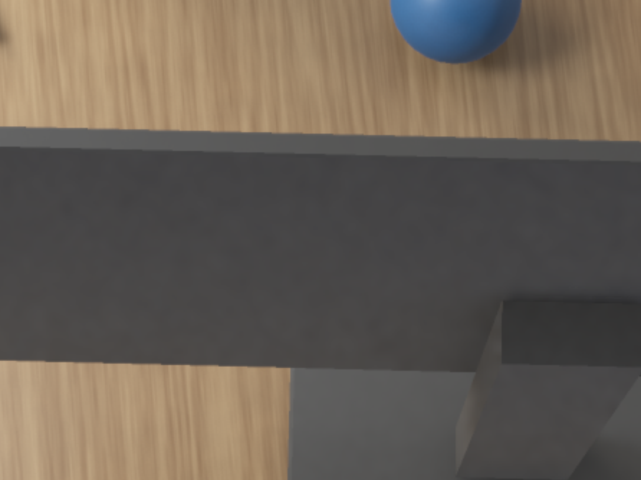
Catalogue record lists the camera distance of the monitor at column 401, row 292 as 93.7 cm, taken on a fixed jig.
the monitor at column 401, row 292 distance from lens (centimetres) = 93.7
